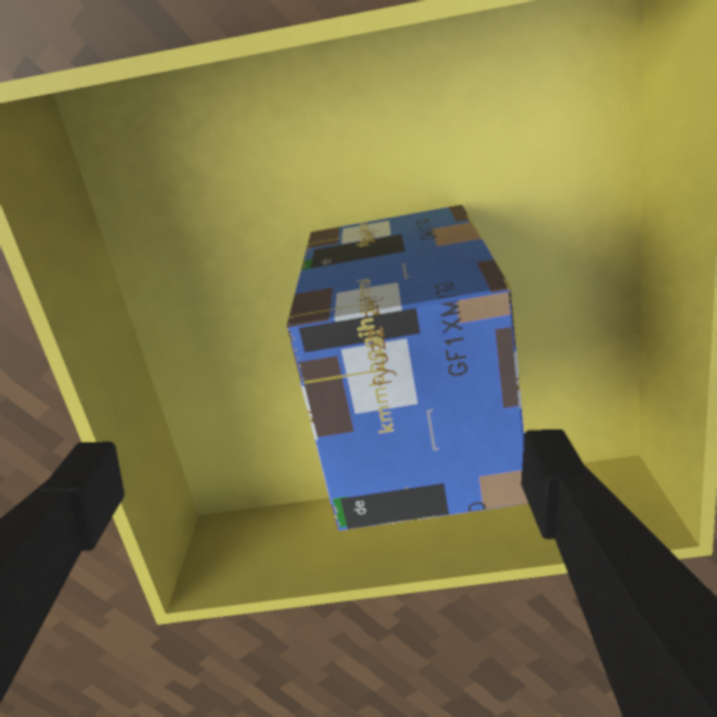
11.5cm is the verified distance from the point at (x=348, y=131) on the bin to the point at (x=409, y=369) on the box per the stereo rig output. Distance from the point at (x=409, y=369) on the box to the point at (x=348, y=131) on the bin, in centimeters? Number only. 11.5
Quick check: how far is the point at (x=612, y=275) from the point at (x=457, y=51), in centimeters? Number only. 11.2
